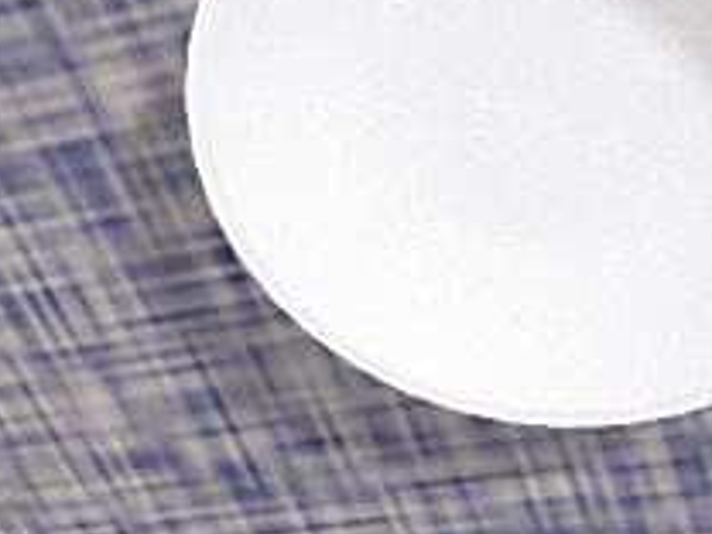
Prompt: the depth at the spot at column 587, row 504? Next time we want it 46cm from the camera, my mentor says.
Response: Looks like 24cm.

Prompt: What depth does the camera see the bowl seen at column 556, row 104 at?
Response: Around 19cm.

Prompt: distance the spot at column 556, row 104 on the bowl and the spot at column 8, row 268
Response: ~10cm

